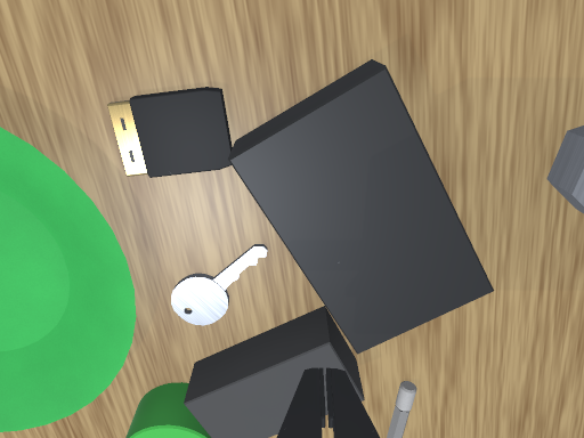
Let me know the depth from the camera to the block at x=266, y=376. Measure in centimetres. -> 21.2
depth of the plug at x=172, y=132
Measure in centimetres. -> 18.9
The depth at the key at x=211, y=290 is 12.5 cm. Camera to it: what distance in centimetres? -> 12.5
